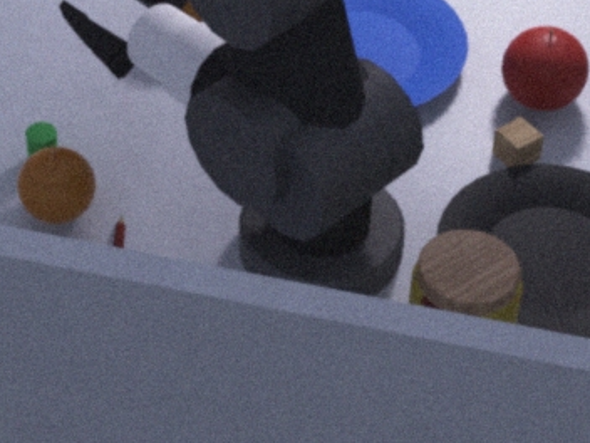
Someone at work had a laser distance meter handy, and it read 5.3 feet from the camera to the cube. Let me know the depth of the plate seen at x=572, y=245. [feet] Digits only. 5.1
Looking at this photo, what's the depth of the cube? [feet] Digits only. 5.3
